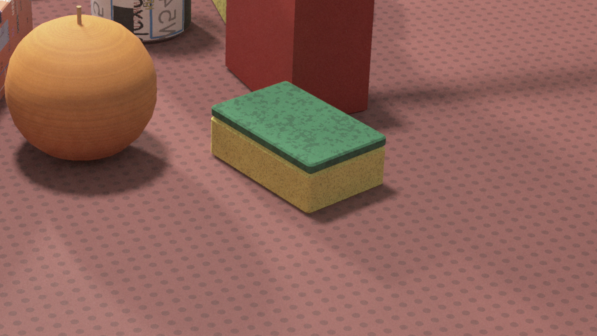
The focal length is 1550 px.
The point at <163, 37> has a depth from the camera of 1.007 meters.
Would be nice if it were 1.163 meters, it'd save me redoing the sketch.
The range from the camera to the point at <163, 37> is 1.007 meters.
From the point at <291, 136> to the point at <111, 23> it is 0.118 meters.
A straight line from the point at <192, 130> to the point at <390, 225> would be 0.149 meters long.
